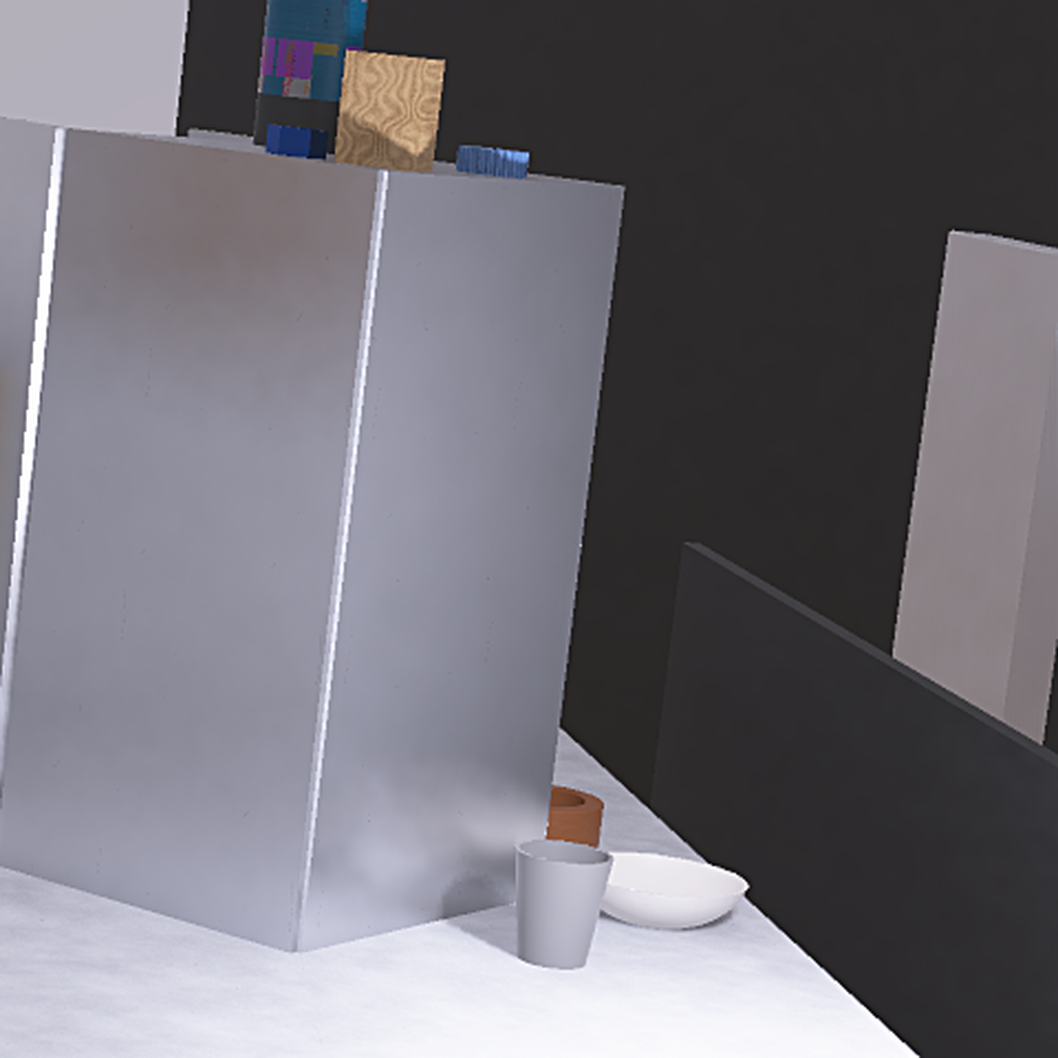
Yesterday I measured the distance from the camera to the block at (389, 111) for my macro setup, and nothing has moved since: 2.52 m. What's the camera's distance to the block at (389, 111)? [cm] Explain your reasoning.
Depth ≈ 252.0 cm (your figure)
So the depth is 252.0 cm.
